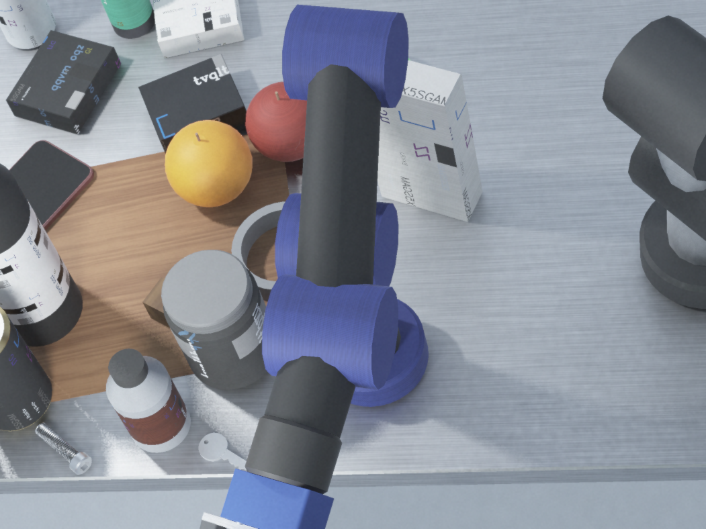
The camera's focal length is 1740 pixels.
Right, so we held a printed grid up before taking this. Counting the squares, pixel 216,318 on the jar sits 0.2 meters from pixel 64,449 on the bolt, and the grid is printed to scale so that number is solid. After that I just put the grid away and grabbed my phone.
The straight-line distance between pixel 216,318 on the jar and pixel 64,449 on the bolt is 0.2 meters.
